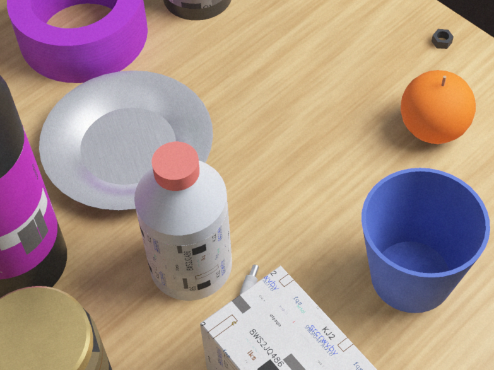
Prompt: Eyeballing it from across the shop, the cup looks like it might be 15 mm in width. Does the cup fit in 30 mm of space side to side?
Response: no

